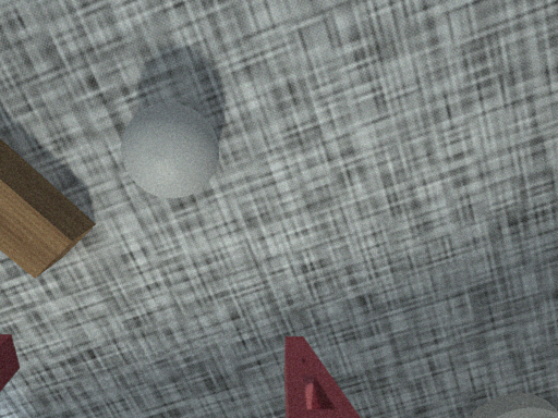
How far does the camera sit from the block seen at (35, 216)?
10.3 inches
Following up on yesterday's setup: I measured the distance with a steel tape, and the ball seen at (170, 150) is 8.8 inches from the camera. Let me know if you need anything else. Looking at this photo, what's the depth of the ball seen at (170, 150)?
8.8 inches
